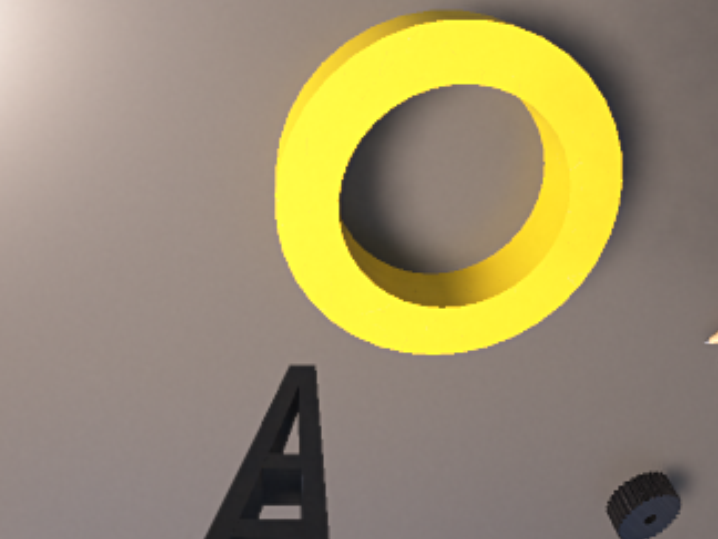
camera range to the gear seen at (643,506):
30.5 centimeters
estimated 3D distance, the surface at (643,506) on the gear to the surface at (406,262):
18.7 centimeters
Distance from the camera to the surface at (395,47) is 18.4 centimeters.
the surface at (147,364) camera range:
25.5 centimeters
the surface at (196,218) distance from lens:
22.8 centimeters
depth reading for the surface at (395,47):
18.4 centimeters
